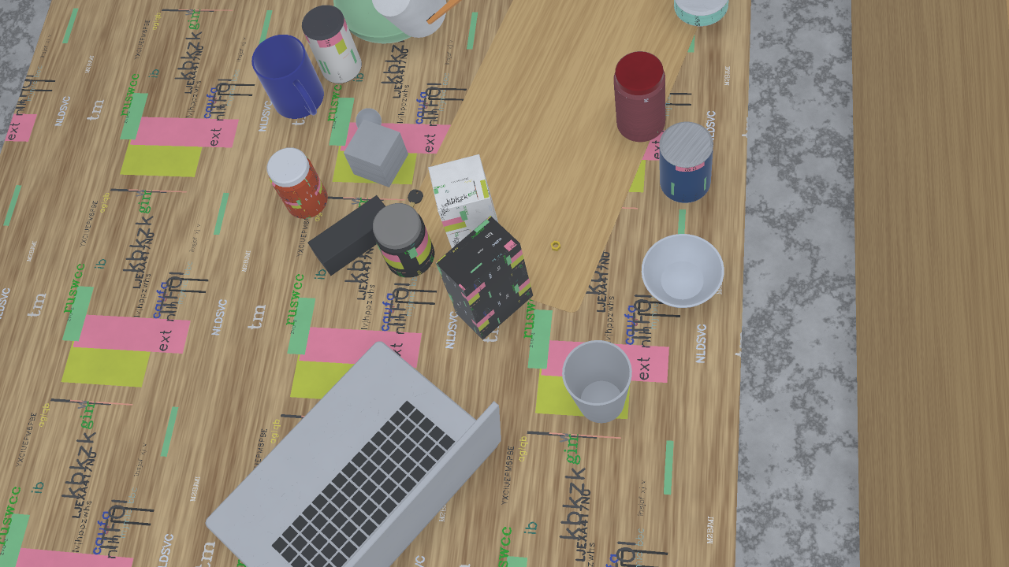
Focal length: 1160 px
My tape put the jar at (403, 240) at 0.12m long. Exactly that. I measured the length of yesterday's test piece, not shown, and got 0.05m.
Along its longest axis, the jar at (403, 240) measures 0.12m.
